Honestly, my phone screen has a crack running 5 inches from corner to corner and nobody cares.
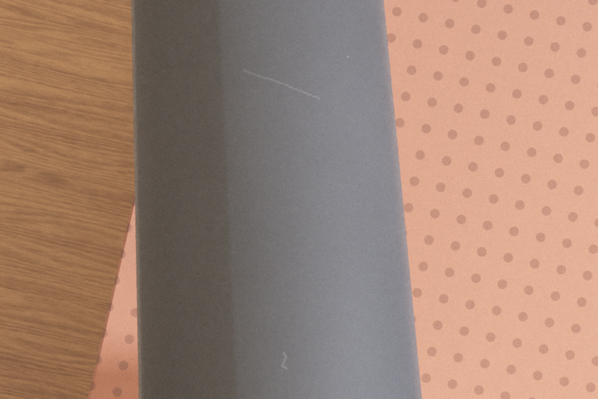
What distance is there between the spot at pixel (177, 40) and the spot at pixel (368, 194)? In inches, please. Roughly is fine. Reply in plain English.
It's about 3 inches.
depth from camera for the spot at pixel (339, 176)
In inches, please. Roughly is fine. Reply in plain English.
About 16 inches.
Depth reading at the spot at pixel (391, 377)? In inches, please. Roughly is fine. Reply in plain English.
About 15 inches from the camera.
